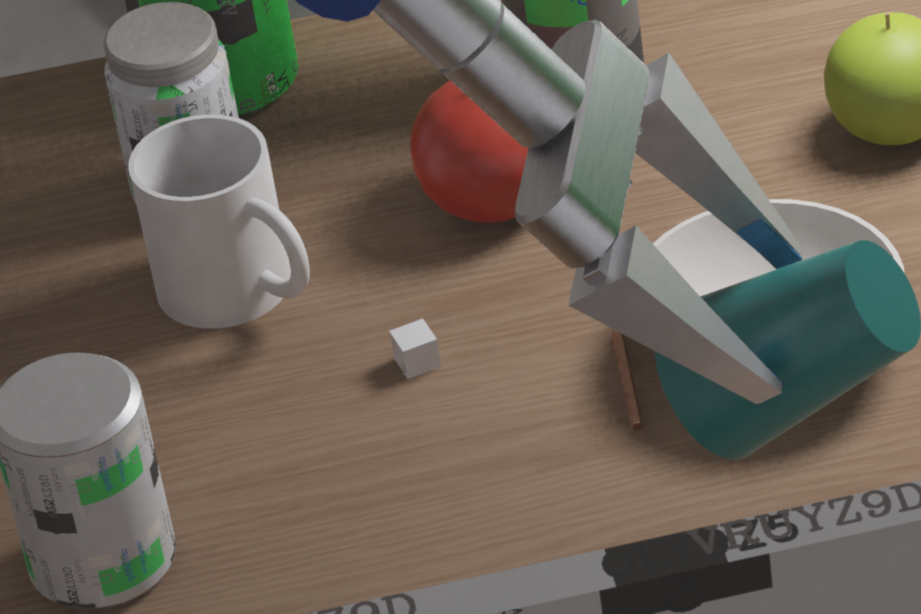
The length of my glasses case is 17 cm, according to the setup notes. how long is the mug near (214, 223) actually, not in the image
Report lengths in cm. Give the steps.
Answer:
Depth ~ 202.7 cm
Opposite edges: (196, 116), (242, 323)
Size in the image = sqrt((242 - 196)**2 + (323 - 116)**2) = 212 px
Focal length ~ 3790 px
Real size = depth * size in the image / focal length = 202.7 * 212 / 3790 = 11.3 cm
